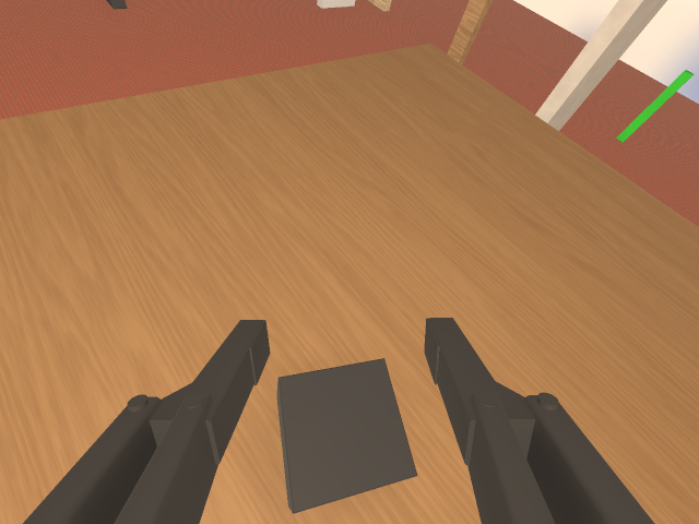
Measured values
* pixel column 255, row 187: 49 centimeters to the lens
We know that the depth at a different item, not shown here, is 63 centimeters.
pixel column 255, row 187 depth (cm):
49
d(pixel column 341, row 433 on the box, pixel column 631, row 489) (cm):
35.2
